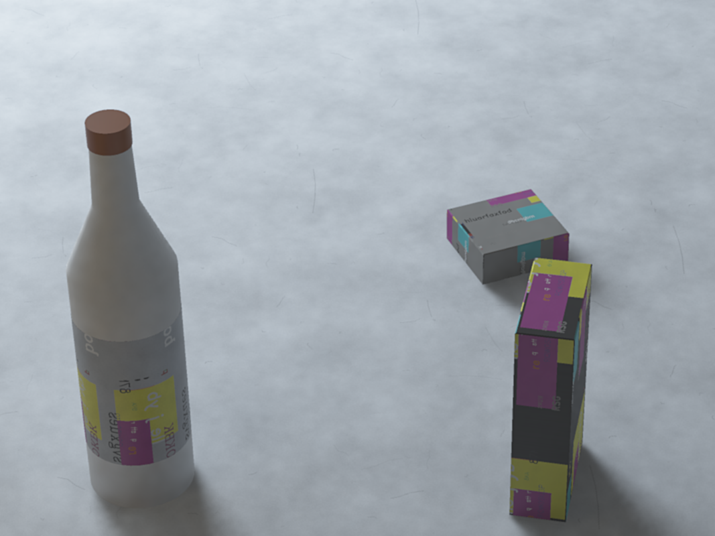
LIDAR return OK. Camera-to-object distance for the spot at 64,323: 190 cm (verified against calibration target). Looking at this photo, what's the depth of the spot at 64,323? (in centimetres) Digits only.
190

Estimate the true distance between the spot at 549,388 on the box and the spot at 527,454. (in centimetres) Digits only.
7

